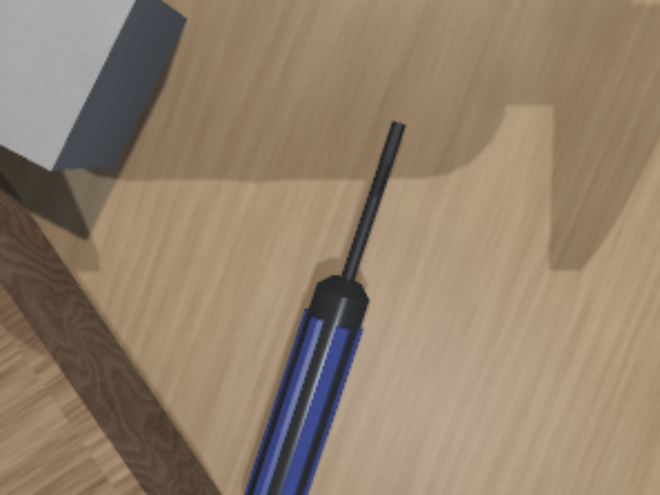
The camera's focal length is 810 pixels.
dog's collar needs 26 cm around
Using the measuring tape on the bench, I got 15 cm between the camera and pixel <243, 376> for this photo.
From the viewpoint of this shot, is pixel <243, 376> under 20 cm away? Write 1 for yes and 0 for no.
1
